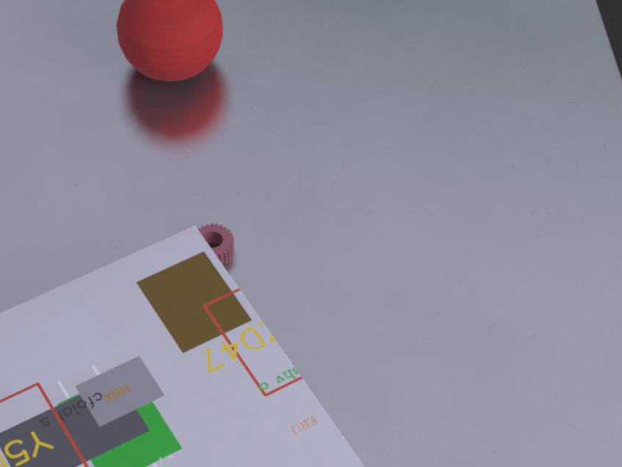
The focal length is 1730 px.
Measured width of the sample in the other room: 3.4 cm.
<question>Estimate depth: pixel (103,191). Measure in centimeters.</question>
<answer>101.9</answer>
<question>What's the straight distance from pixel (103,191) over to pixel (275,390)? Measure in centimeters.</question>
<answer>21.2</answer>
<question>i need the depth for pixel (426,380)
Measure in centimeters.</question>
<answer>93.9</answer>
